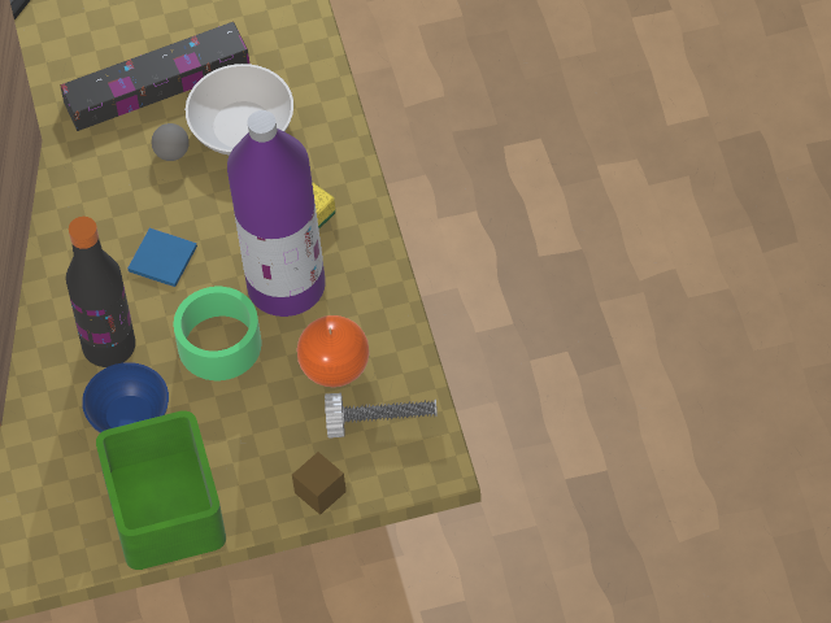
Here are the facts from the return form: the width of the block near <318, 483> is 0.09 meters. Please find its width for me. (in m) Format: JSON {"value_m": 0.09}
